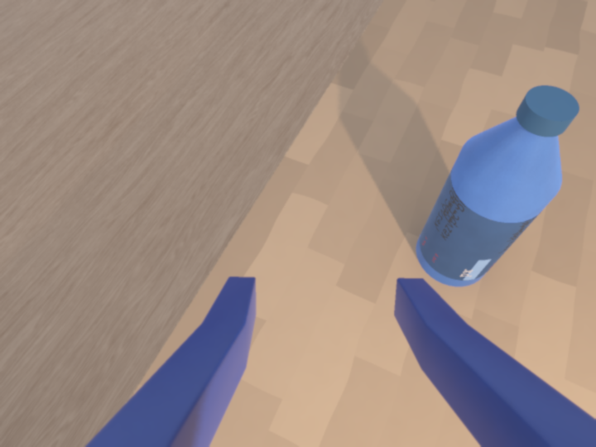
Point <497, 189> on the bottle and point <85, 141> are 1835 mm apart.
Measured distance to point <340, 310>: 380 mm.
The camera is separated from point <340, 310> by 380 mm.
